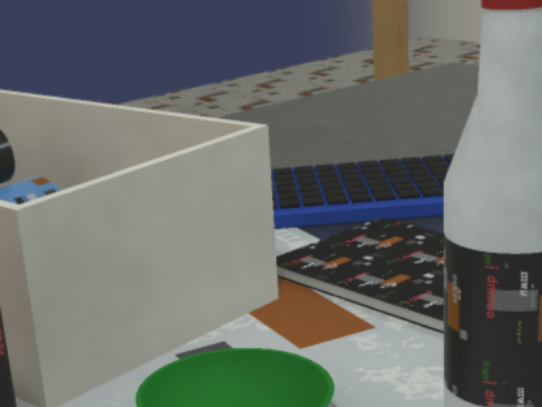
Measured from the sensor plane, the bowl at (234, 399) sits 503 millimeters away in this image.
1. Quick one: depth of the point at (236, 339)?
Approximately 576 millimeters
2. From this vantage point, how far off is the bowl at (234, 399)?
503 millimeters
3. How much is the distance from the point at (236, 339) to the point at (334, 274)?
Approximately 87 millimeters
